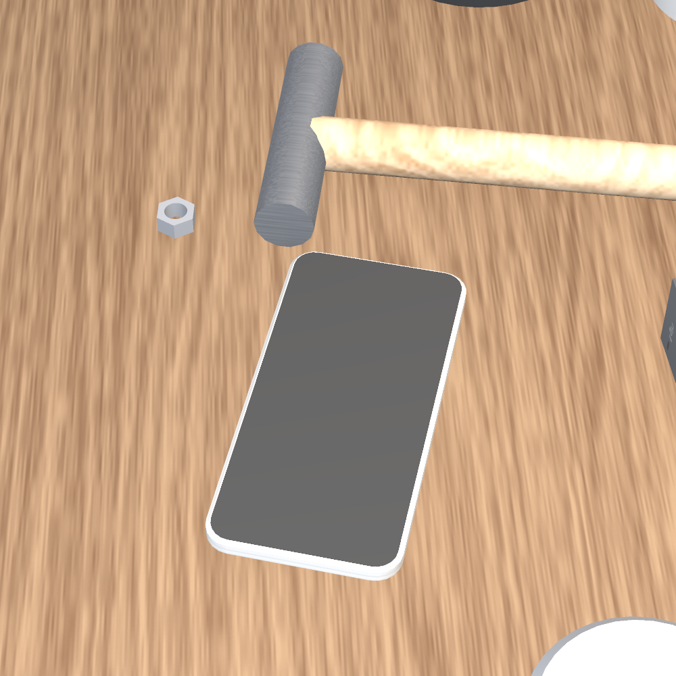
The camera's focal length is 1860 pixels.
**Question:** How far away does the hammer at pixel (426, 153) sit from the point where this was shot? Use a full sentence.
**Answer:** The hammer at pixel (426, 153) sits 83.8 cm from the camera.

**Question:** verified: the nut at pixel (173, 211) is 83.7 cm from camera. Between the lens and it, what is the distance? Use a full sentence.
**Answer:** The range from the camera to the nut at pixel (173, 211) is 83.7 cm.

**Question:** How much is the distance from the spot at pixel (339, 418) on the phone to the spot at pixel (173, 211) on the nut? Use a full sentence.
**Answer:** From the spot at pixel (339, 418) on the phone to the spot at pixel (173, 211) on the nut it is 14.4 cm.

